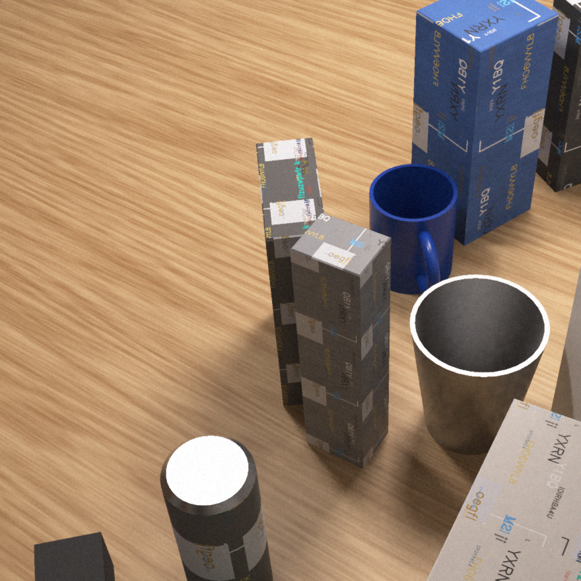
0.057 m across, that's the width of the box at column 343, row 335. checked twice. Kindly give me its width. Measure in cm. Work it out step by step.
Actual span = 5.7 cm (as stated)
No estimate is needed, so the answer is 5.7 cm.
